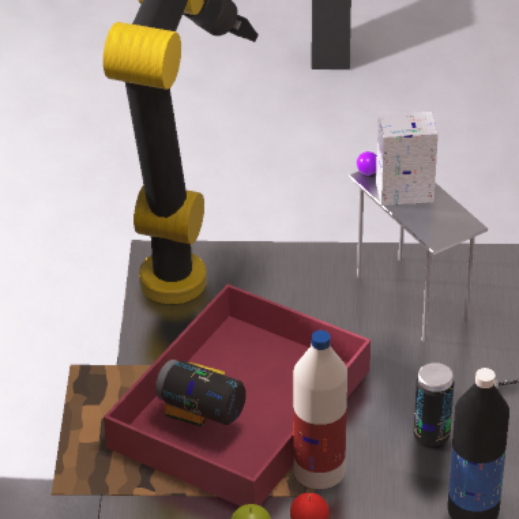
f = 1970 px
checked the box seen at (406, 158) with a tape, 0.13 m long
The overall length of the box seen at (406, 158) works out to 0.13 m.
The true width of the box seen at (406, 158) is 0.08 m.
